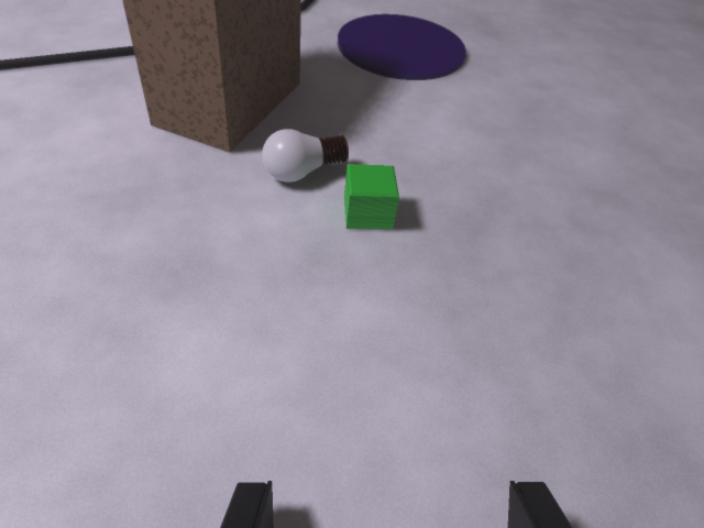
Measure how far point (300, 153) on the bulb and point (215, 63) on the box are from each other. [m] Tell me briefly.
About 0.057 m apart.
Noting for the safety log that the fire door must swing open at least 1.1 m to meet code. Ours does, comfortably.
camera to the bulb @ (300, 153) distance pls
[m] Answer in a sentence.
It's about 0.255 m away.
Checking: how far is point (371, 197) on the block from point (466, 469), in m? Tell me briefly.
approx 0.12 m
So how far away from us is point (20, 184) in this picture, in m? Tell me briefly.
Depth: 0.253 m.
